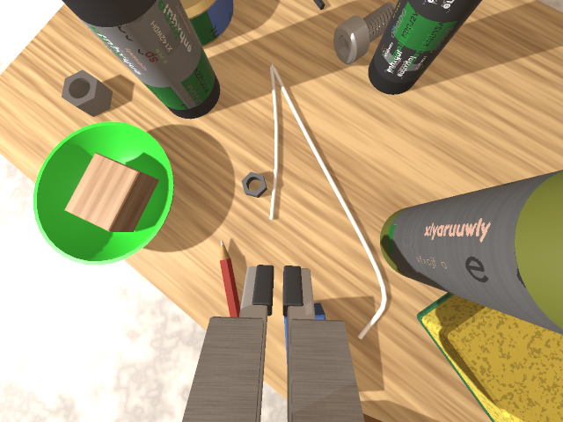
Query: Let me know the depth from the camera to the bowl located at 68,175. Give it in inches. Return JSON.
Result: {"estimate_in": 7.2}
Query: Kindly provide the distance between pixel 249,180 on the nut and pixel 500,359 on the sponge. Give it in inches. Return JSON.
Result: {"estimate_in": 8.4}
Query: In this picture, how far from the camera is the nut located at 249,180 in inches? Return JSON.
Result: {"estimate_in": 7.3}
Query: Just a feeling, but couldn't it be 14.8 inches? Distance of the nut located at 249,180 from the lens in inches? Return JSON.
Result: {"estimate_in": 7.3}
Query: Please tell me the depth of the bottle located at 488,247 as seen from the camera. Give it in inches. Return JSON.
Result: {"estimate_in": 3.2}
